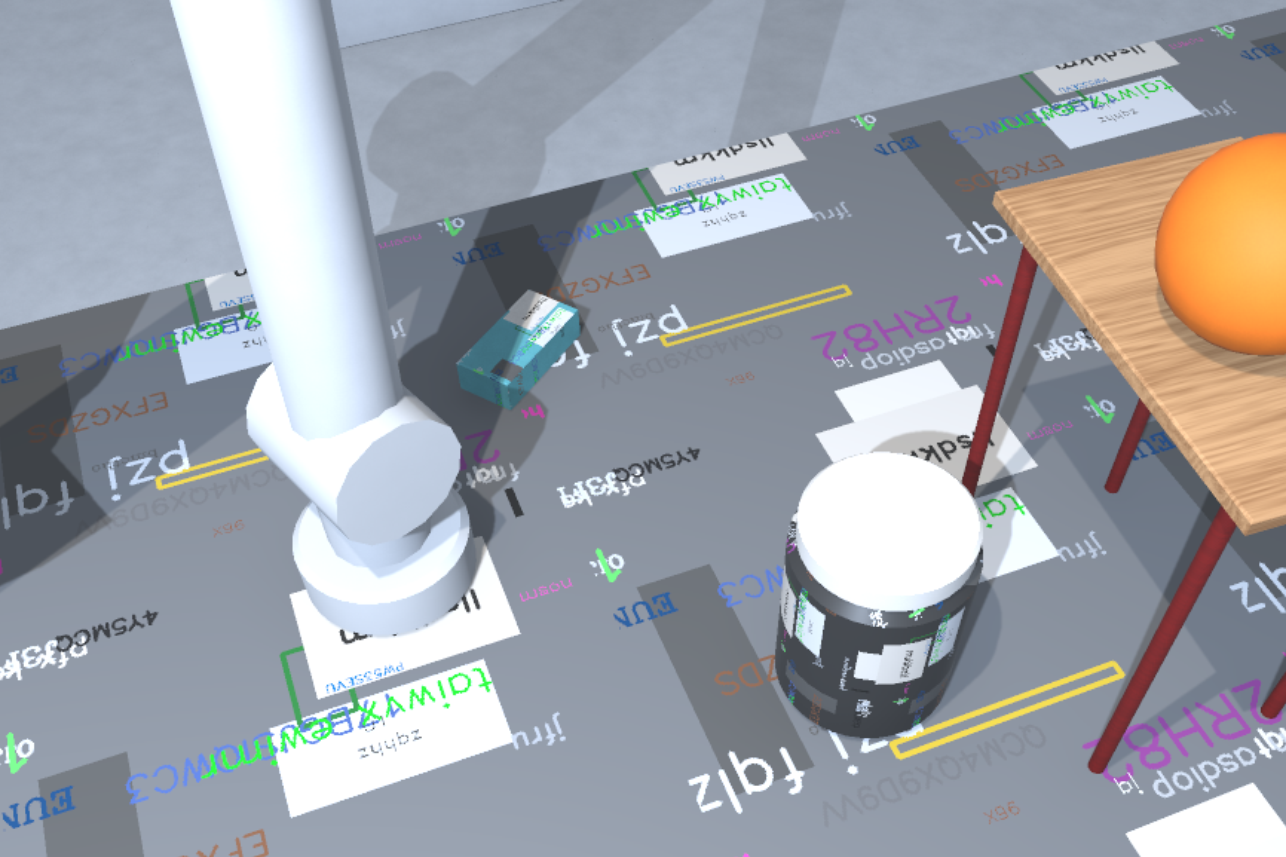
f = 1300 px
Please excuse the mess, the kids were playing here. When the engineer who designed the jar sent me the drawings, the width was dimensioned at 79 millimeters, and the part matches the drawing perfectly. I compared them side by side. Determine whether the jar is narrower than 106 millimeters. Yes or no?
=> Yes
